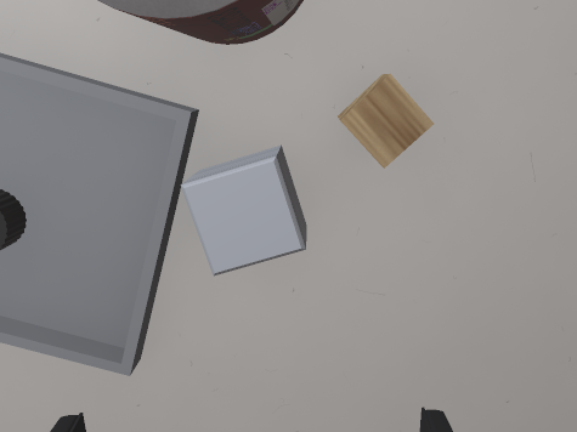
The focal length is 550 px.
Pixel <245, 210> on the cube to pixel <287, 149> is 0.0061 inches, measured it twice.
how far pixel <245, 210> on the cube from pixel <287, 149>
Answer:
I think there's been a mix-up: it looks like 1.8 inches, not 0.0061 inches.
